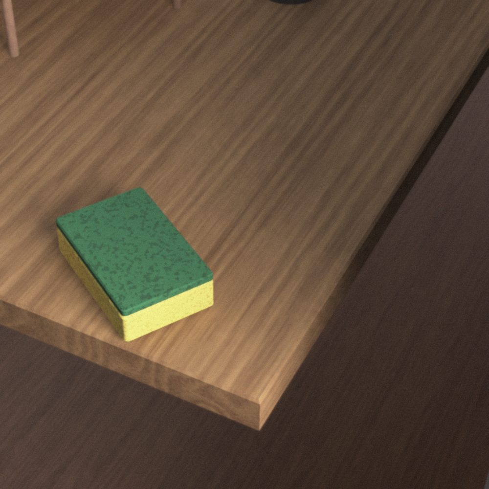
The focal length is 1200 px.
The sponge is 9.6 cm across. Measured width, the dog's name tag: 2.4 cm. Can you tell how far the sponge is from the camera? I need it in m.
1.056

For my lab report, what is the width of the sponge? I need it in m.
0.096

